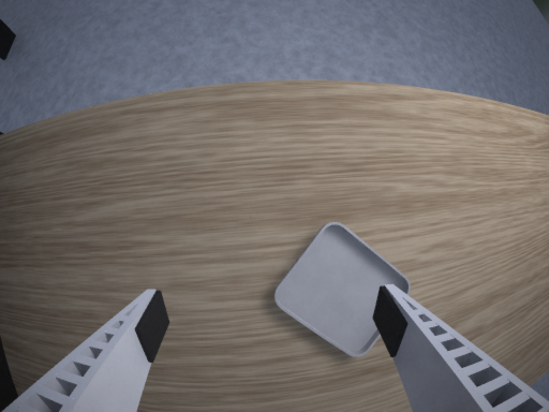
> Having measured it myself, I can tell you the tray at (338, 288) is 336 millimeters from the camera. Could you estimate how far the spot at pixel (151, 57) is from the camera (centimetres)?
The camera is separated from the spot at pixel (151, 57) by 127.2 centimetres.
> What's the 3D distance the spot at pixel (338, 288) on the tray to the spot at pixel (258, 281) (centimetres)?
The direct distance between the spot at pixel (338, 288) on the tray and the spot at pixel (258, 281) works out to 10.4 centimetres.
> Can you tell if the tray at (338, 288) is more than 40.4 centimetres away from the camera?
No.
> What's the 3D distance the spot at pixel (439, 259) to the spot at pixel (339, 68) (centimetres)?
The vector from the spot at pixel (439, 259) to the spot at pixel (339, 68) has a length of 130.3 centimetres.
